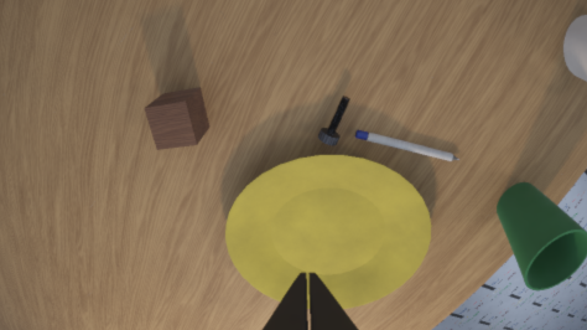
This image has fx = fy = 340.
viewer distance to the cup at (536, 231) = 10 in
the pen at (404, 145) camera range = 12 in
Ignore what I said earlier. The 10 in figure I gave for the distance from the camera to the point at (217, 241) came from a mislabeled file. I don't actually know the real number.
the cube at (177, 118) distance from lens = 11 in
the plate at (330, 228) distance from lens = 15 in
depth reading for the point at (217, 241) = 16 in
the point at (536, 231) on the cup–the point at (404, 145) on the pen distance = 6 in
